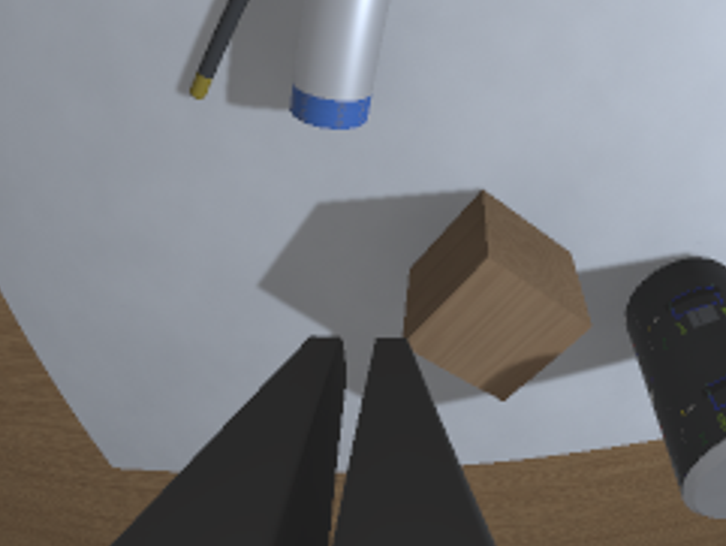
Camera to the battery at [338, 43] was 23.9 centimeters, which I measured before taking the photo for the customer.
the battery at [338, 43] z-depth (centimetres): 23.9
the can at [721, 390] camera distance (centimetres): 23.3
